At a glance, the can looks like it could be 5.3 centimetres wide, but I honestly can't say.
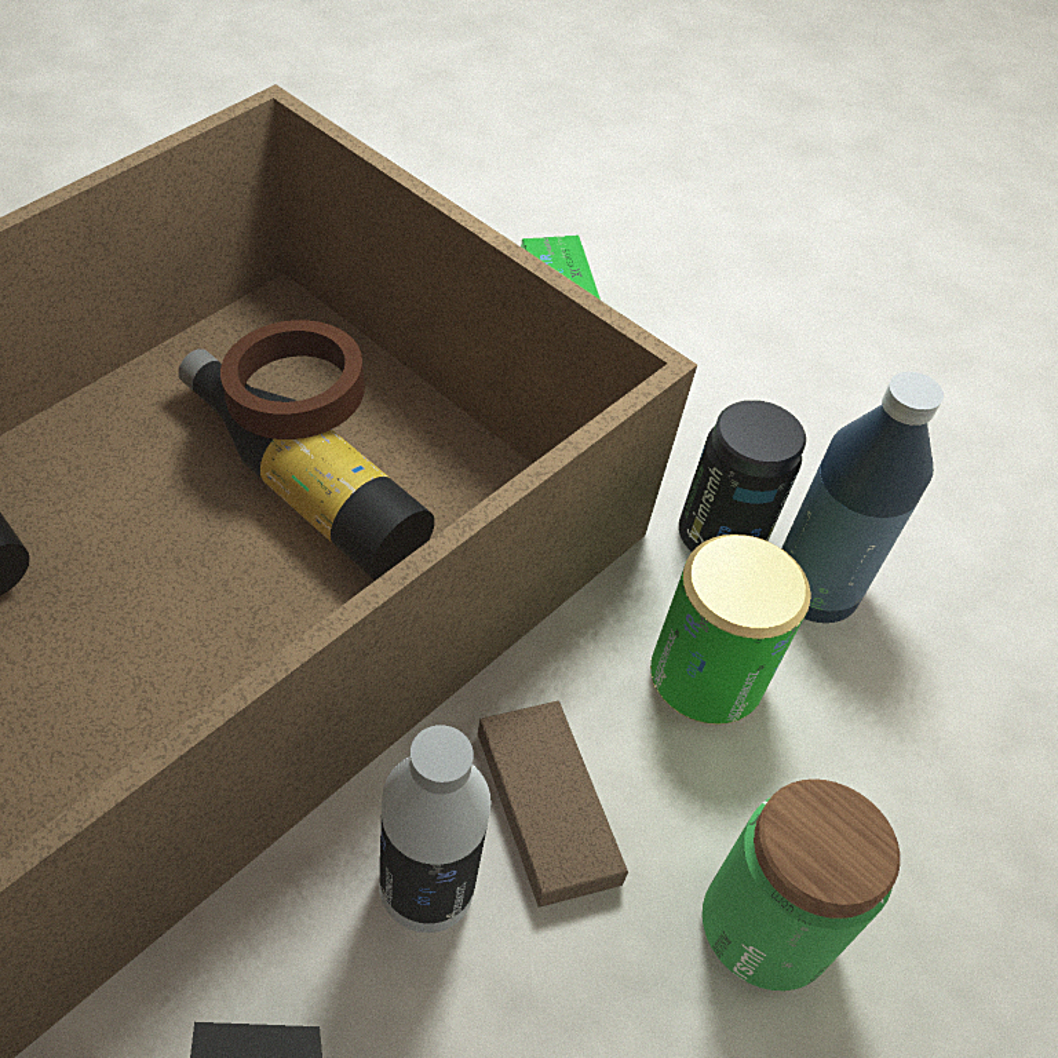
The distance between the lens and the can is 69.2 centimetres.
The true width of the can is 7 centimetres.
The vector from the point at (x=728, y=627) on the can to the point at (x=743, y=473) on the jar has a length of 12.7 centimetres.
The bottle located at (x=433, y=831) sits 59.3 centimetres from the camera.
